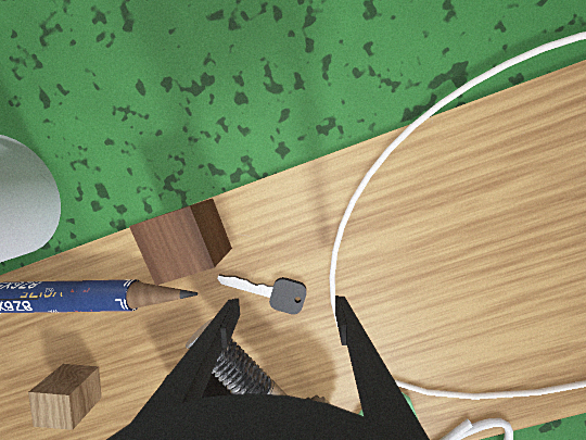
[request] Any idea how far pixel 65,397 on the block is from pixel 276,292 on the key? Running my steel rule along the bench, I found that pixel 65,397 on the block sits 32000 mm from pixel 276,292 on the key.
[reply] I think there's been a mix-up: it looks like 136 mm, not 32000 mm.
